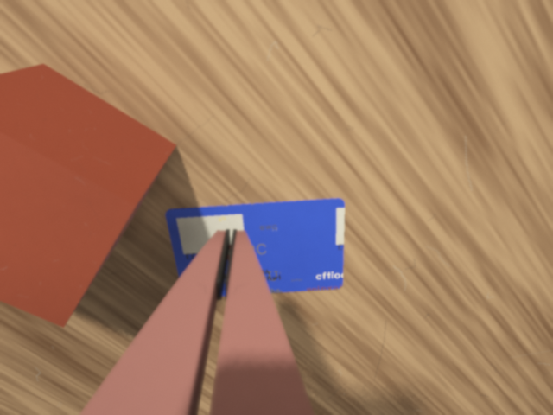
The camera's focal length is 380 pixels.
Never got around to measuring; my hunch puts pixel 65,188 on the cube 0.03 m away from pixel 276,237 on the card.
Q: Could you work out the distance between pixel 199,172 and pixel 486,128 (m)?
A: 0.129 m or so.
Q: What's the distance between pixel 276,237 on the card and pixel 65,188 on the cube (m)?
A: Roughly 0.102 m in a straight line.
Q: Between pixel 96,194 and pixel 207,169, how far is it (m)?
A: approx 0.066 m
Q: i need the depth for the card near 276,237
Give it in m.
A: 0.19 m or so.
